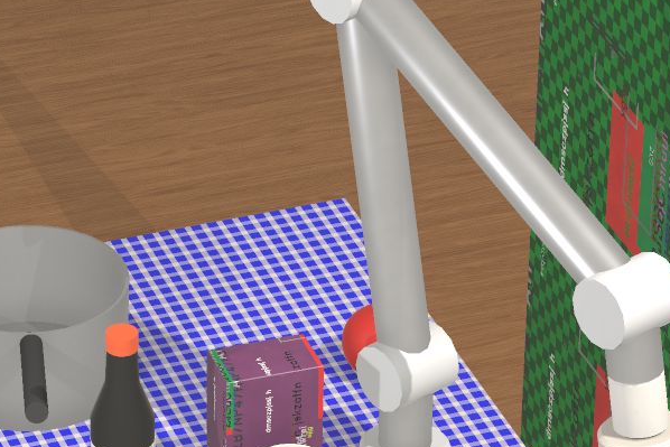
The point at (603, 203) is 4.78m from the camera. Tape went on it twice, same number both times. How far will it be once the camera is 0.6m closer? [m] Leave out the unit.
4.18
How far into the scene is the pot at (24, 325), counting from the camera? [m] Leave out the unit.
4.64
